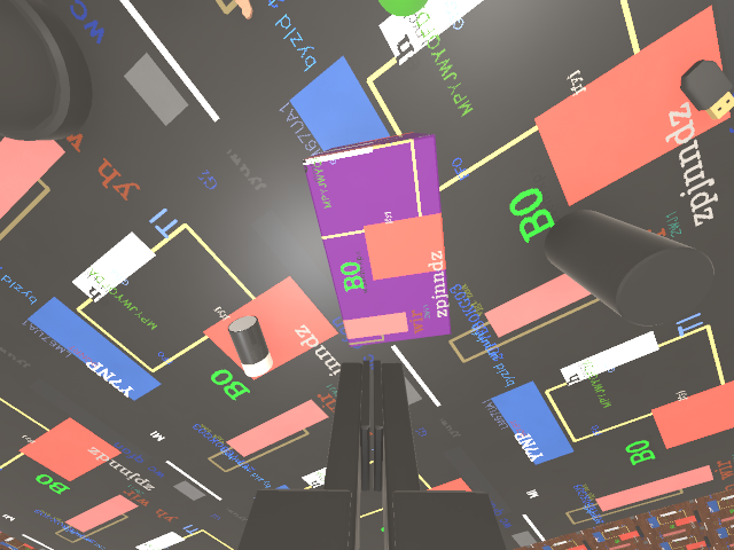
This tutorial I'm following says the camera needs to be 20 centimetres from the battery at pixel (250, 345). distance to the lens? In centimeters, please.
26.8

